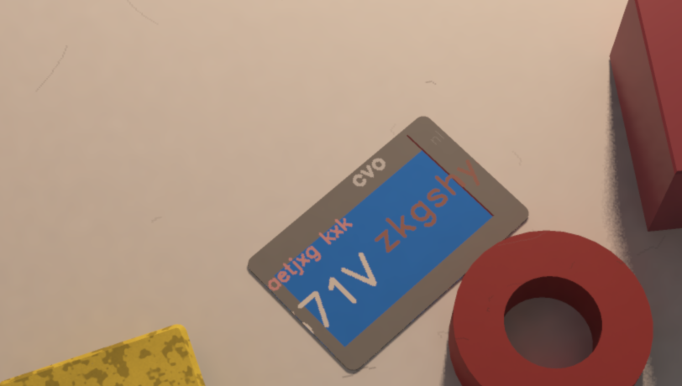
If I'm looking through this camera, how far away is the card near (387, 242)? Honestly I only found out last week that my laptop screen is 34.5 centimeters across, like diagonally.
approximately 54.6 centimeters

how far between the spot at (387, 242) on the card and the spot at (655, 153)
approximately 9.5 centimeters

